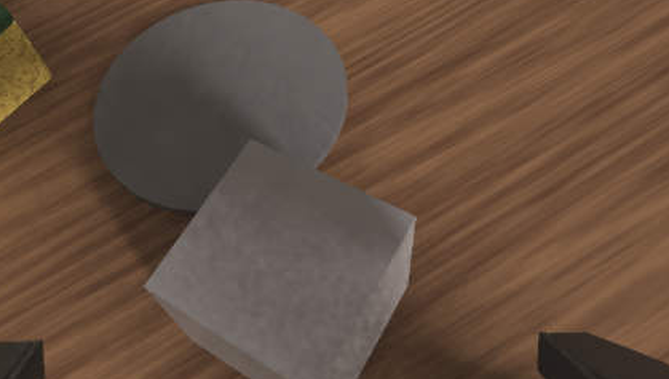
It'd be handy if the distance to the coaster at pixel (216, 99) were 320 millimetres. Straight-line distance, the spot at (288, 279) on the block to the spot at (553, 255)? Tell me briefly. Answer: Somewhere around 92 millimetres.
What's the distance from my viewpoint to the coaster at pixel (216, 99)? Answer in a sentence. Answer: It's roughly 233 millimetres from the lens.
